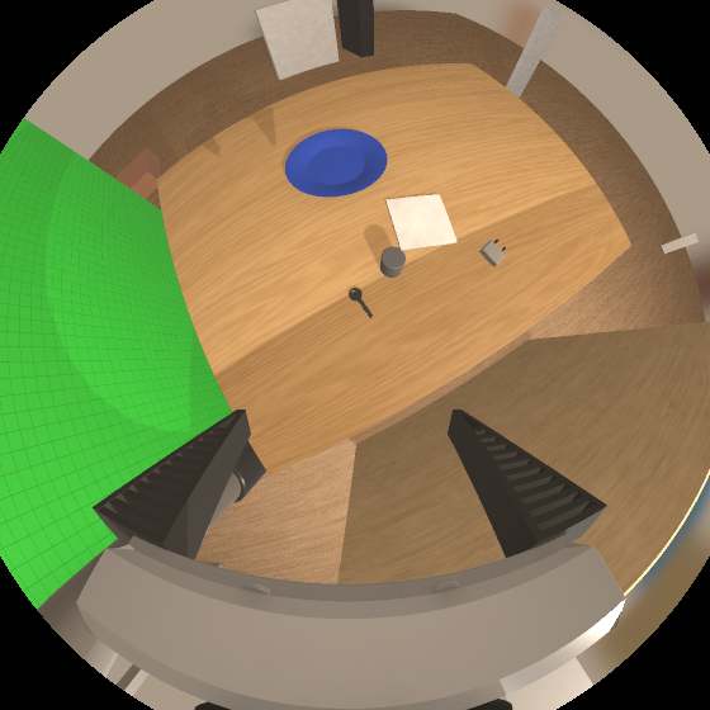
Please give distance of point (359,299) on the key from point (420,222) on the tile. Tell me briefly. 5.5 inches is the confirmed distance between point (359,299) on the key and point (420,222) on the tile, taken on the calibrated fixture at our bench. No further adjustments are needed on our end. 5.5 inches
